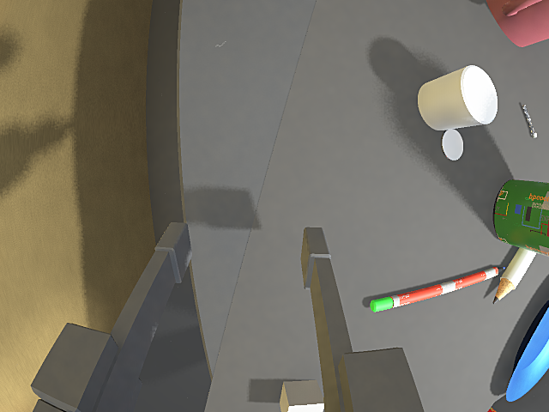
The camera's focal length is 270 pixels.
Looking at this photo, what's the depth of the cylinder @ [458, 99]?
Approx. 11.1 cm.

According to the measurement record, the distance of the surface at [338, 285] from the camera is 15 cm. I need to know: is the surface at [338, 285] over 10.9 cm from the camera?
Yes.

